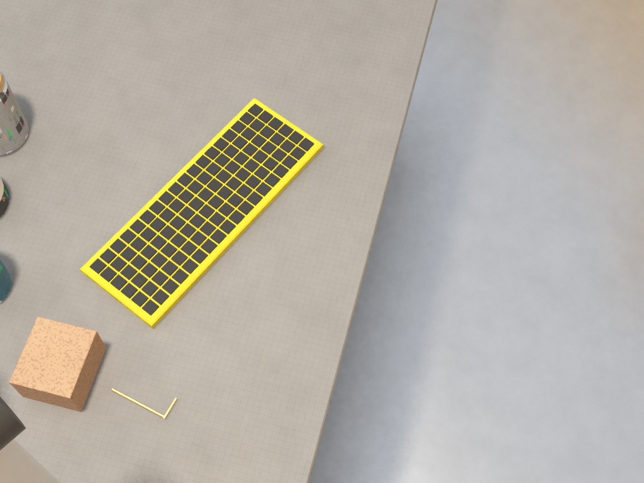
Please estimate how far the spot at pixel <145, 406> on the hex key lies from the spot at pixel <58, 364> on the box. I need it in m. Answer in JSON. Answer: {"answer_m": 0.118}
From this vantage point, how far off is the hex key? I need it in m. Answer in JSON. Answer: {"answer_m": 1.099}
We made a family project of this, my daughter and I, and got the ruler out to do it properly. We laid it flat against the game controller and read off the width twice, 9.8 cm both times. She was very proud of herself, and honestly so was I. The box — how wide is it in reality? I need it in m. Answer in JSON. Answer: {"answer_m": 0.091}
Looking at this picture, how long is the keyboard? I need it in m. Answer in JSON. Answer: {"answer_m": 0.358}
